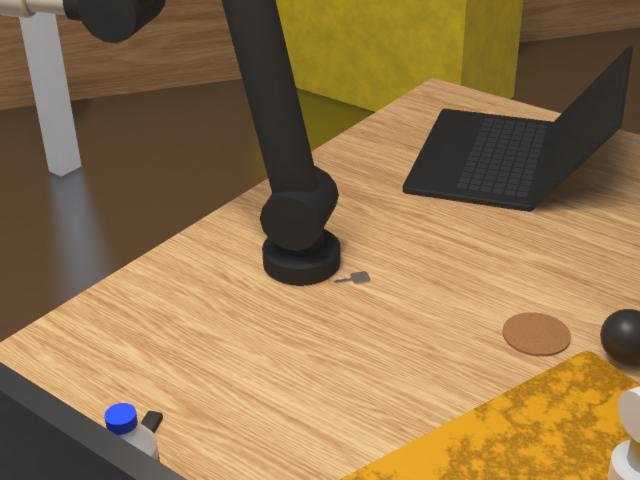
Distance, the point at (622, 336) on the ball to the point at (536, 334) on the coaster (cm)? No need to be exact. 12
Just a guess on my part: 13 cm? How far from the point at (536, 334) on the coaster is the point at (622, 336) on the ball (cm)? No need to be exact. 12
